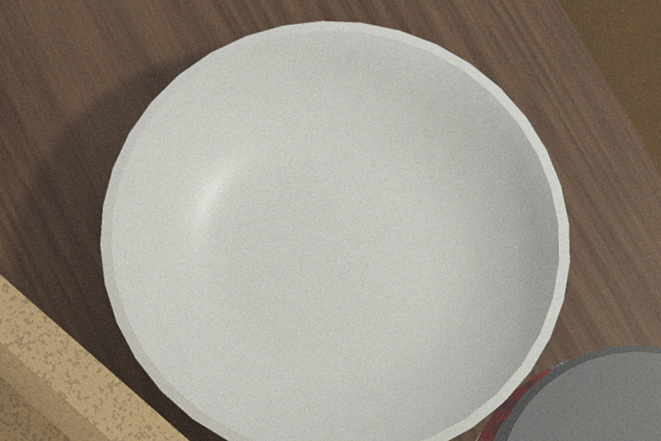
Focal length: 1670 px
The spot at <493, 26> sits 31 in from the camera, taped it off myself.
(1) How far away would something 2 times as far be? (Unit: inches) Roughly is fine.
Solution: 62
